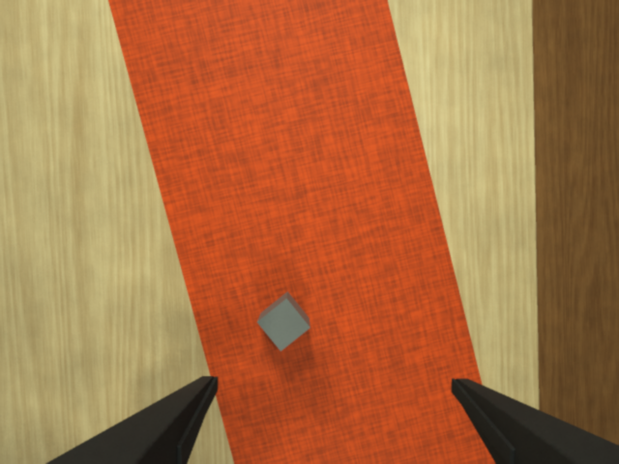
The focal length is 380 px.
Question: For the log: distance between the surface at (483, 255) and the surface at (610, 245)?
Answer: Measured point to point, the surface at (483, 255) and the surface at (610, 245) are 1.096 m apart.

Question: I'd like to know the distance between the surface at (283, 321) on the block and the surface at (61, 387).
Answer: As the crow flies, the surface at (283, 321) on the block to the surface at (61, 387) is 0.196 m.

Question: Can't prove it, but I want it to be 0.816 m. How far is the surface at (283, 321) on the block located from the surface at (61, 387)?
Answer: Between the surface at (283, 321) on the block and the surface at (61, 387), the distance is 0.196 m.

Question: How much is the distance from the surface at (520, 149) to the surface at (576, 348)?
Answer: A string stretched from the surface at (520, 149) to the surface at (576, 348) would measure 1.101 m.

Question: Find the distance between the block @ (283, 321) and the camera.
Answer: The camera depth at the block @ (283, 321) is 0.282 m.

